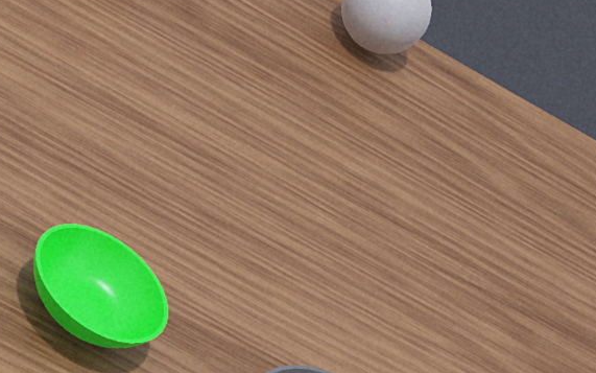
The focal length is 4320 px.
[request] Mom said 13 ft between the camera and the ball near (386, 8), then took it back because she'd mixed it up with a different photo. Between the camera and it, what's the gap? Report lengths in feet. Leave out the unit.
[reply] 10.4
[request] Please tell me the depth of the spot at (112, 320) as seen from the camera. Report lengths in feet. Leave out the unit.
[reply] 9.2
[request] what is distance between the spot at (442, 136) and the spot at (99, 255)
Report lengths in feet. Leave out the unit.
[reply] 1.4
